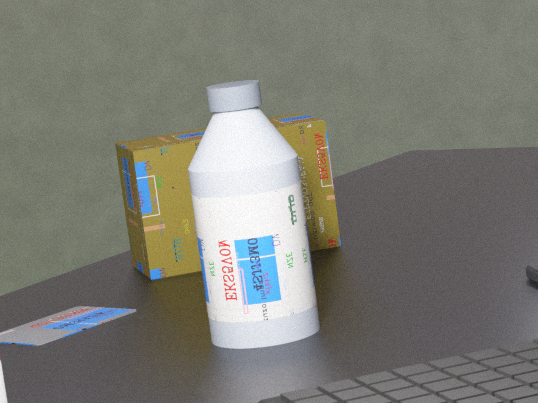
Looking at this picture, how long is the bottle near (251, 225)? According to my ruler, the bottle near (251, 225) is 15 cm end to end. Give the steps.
True size = 15.0 cm, as given
There's nothing to calculate: the length is 15.0 cm.
